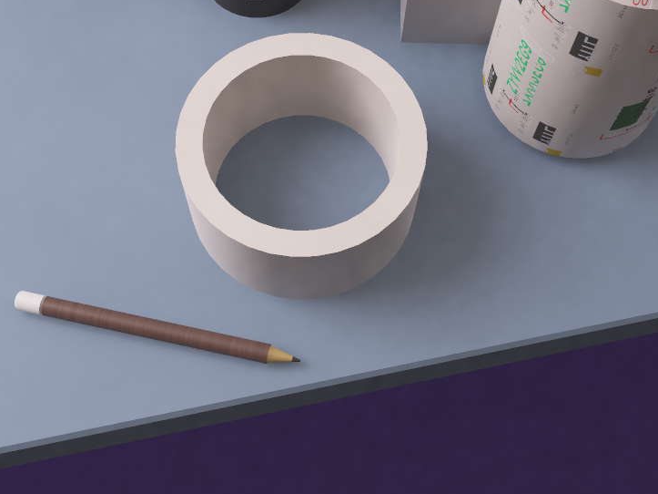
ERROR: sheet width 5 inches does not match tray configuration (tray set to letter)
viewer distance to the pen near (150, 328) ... 15 inches.
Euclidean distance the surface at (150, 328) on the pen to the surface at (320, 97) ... 5 inches.
